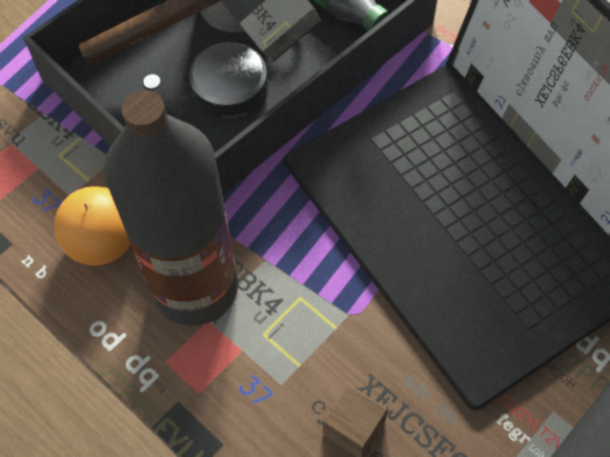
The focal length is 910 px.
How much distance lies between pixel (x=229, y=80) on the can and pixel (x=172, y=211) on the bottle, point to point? 33.2 cm.
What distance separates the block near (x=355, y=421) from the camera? 81.5 cm.
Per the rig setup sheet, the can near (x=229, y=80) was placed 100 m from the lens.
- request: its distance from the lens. Roughly 99.6 cm. The 100 m figure must have the wrong number or unit.
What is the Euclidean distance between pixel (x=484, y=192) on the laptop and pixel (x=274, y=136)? 22.9 cm.
